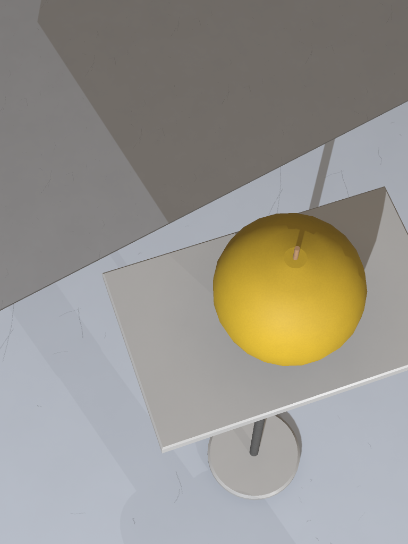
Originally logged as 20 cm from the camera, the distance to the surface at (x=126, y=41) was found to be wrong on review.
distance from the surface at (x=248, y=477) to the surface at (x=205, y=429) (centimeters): 29.6
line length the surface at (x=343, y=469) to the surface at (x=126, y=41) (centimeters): 126
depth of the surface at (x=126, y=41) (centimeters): 190.2
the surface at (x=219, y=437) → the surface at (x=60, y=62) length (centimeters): 121.2
